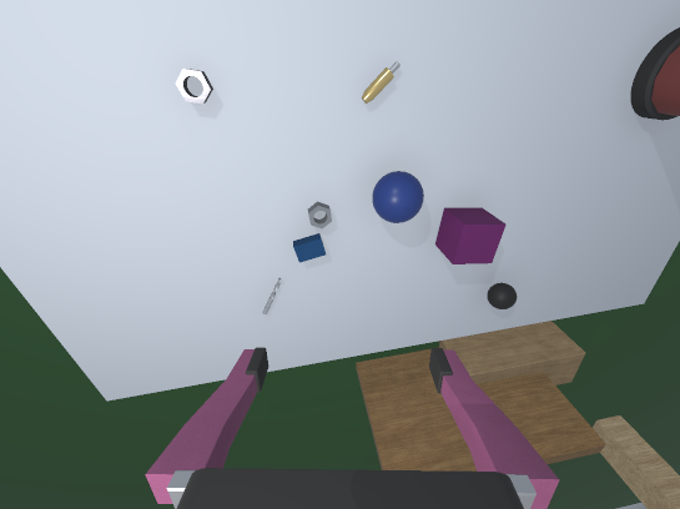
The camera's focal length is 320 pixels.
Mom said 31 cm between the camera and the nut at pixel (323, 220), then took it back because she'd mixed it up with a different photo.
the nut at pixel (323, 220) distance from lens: 38 cm.
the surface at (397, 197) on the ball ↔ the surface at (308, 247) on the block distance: 12 cm.
